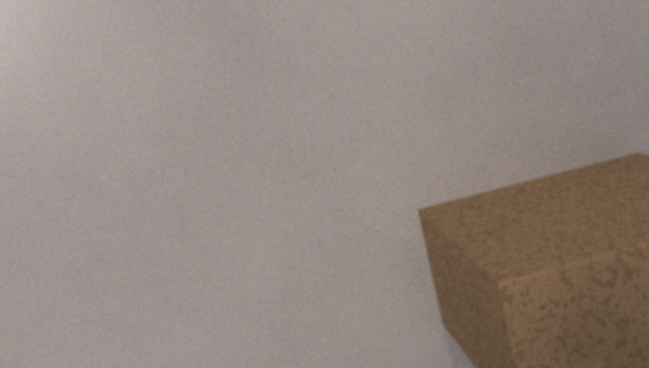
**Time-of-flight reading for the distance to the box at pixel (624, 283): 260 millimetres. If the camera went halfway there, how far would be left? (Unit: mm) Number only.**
130

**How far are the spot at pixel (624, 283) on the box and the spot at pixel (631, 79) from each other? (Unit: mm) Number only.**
135

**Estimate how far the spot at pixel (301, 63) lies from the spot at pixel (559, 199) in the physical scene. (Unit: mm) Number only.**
112

